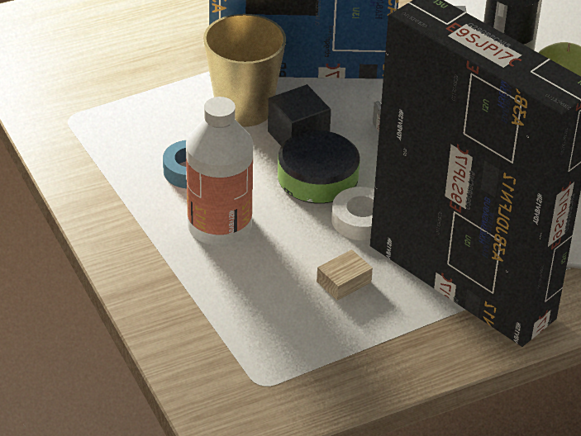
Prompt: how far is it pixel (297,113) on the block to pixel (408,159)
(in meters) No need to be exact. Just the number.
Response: 0.2

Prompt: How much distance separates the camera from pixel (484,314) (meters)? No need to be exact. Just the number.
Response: 1.7

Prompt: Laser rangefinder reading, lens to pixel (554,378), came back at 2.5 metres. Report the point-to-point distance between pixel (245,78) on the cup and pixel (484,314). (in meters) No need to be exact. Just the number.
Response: 0.4

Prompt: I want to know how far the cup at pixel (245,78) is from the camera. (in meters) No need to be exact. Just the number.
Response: 1.9

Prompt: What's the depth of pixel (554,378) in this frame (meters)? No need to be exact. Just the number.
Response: 2.5

